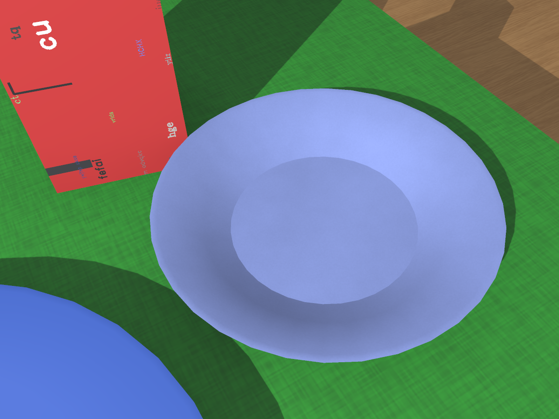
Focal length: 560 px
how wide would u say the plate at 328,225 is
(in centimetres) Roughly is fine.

Just about 16 centimeters.

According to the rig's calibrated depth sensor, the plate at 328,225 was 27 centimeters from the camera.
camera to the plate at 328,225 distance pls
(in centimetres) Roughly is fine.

The stated value is 27 centimeters.

